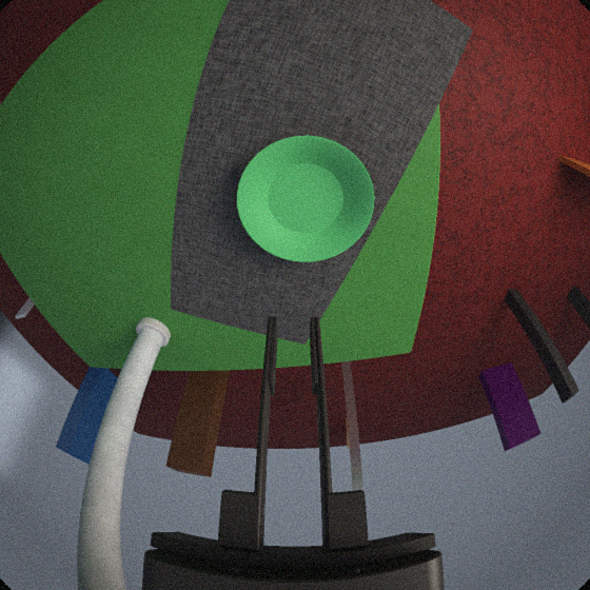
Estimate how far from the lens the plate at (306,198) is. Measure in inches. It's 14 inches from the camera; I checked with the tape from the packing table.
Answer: 14 inches.
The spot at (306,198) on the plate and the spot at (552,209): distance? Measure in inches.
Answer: 76.9 inches.
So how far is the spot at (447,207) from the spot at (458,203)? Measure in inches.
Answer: 3.1 inches.
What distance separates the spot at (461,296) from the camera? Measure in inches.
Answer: 62.5 inches.
